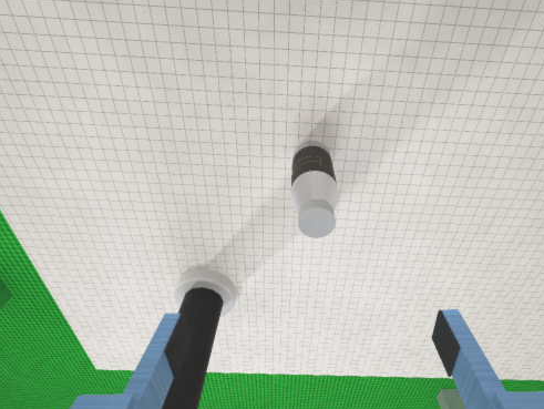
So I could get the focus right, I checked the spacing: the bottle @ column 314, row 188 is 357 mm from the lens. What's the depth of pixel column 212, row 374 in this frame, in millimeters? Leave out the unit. 2990
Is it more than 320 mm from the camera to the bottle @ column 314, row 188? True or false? True
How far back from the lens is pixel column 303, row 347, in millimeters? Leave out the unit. 756
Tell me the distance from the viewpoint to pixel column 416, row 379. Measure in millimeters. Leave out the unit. 2865
